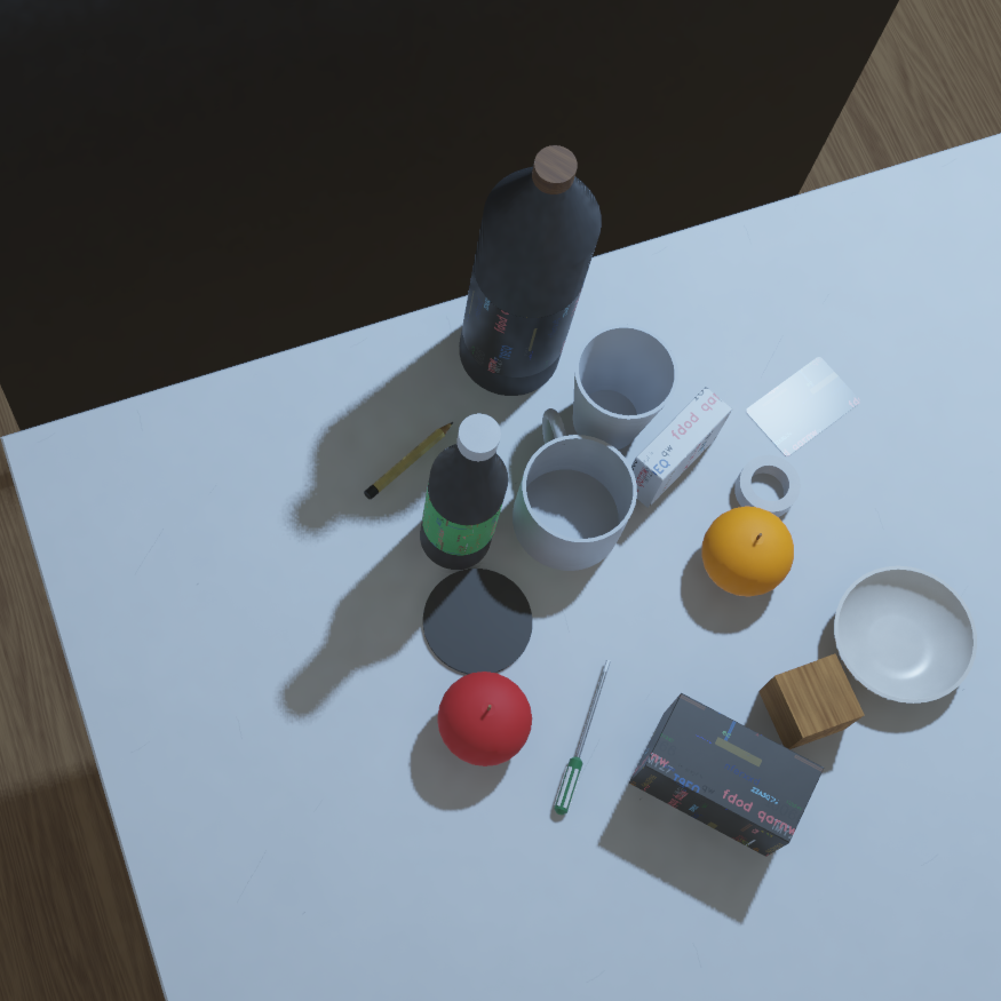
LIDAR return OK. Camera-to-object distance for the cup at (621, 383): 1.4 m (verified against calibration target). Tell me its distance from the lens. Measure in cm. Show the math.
Depth = 140.0 cm (from the question)
There's nothing to calculate: the depth is 140.0 cm.
